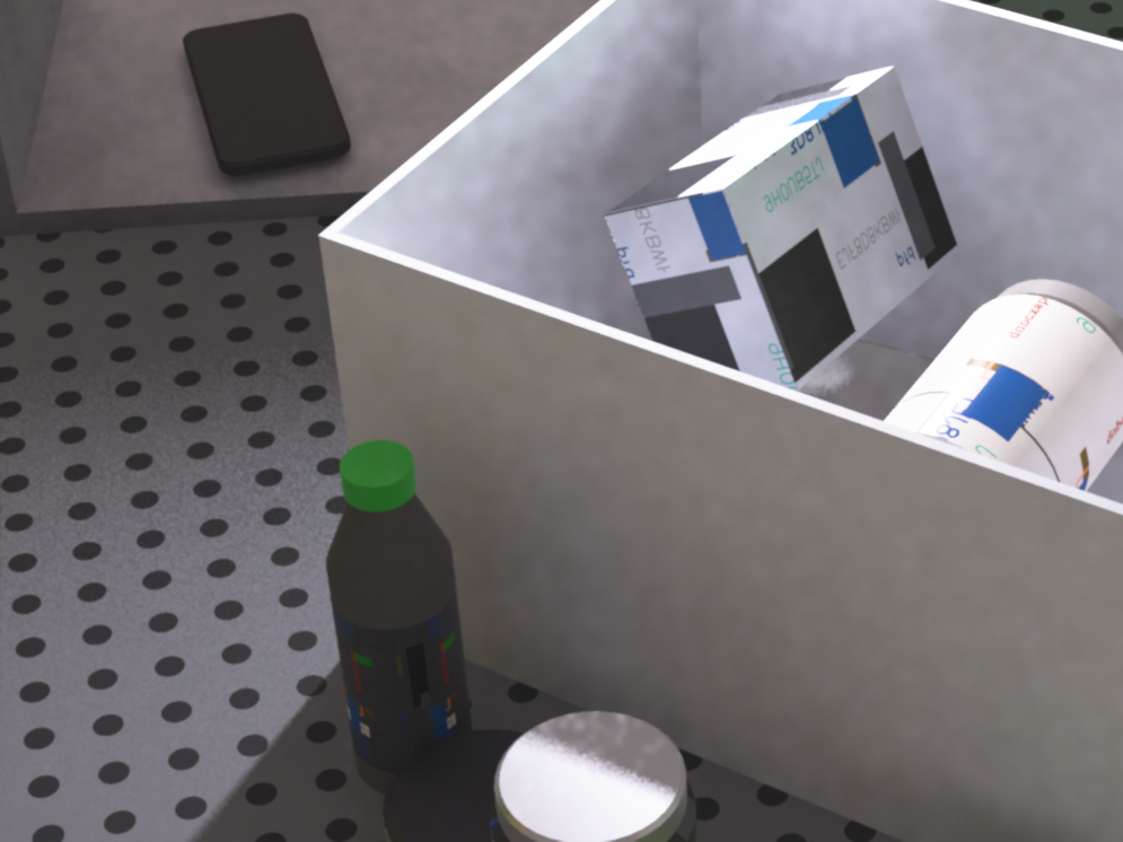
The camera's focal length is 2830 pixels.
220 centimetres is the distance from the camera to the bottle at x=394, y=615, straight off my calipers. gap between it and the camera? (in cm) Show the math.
Depth ≈ 220.0 cm (as stated)
Answer: 220.0 cm
